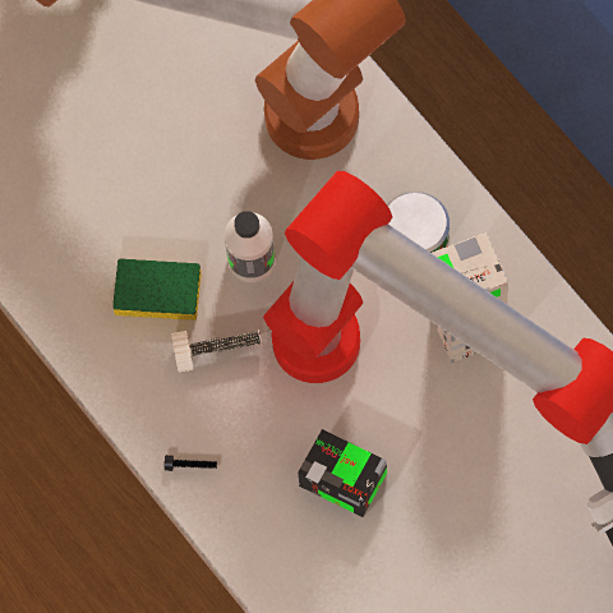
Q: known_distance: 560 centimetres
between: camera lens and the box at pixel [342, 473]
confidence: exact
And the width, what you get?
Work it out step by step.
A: Depth ~ 560.0 cm (given)
Edge pixels: (308, 456), (377, 490)
Apparent size = sqrt((377 - 308)**2 + (490 - 456)**2) = 77 px
Focal length ~ 3520 px
Physical size = depth * apparent size / focal length = 560.0 * 77 / 3520 = 12.2 cm
